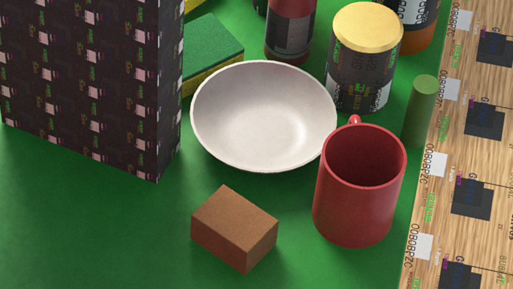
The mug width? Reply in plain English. Around 0.08 m, I'd say.
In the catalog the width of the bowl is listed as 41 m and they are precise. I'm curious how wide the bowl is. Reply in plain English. That 41 m doesn't fit this picture. I'd estimate 0.16 m.
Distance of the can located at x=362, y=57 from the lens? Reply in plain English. About 1.4 m.
